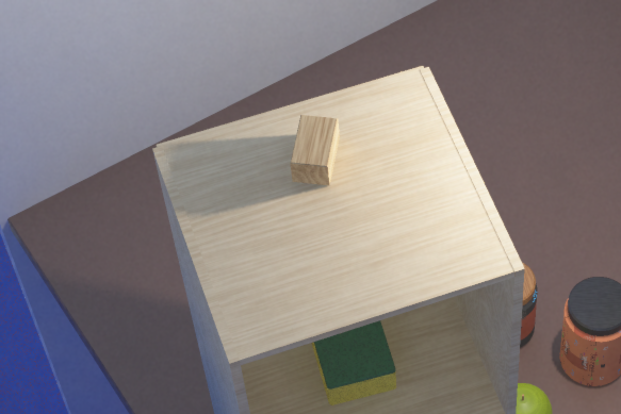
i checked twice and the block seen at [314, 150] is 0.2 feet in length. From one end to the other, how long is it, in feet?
0.2 feet.
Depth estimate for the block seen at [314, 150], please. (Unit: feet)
5.4 feet.
